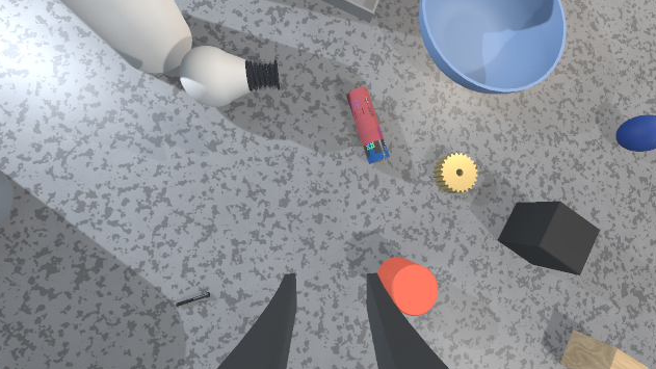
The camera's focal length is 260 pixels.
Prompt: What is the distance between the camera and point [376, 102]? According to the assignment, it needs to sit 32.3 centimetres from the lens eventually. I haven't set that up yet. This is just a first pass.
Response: It's roughly 26.6 centimetres from the lens.

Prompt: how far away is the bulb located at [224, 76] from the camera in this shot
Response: It's 20.4 centimetres away.

